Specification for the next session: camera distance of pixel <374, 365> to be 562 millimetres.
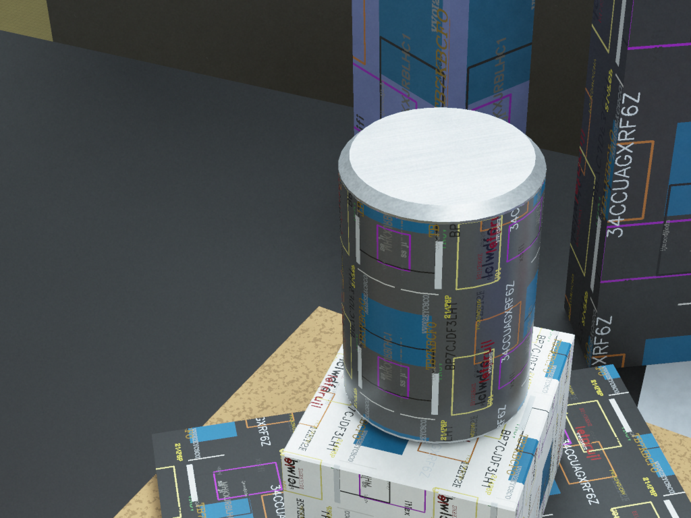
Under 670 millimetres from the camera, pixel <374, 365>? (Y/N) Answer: Y.
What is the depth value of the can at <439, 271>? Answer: 459 millimetres.
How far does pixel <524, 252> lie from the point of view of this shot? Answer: 471 millimetres.
